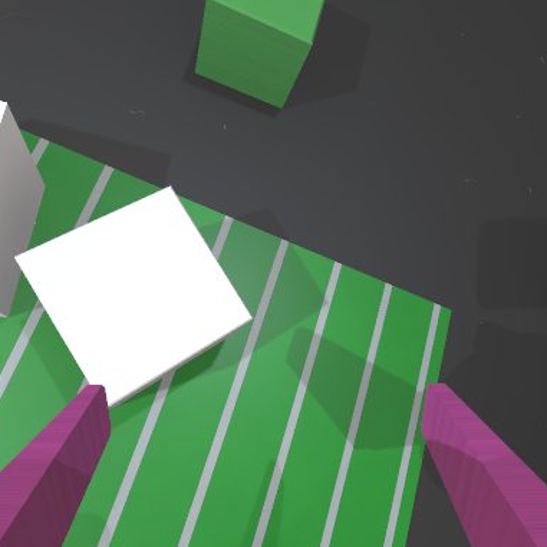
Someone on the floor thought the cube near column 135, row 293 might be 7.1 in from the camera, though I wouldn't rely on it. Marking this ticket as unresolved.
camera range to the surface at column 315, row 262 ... 7.4 in
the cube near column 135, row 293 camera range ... 4.7 in
